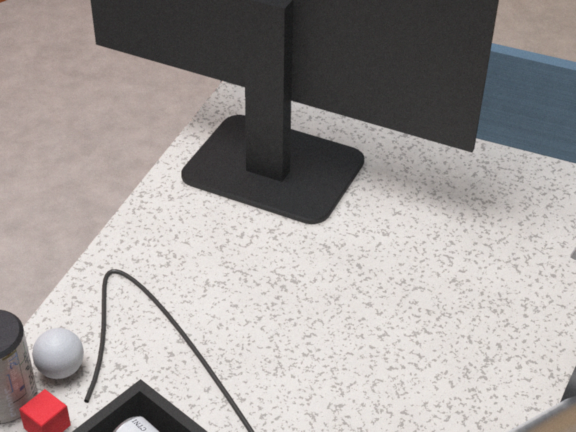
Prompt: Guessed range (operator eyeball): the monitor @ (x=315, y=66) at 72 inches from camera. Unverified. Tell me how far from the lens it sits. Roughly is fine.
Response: 53 inches

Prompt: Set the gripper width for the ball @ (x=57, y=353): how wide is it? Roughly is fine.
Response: 2 inches

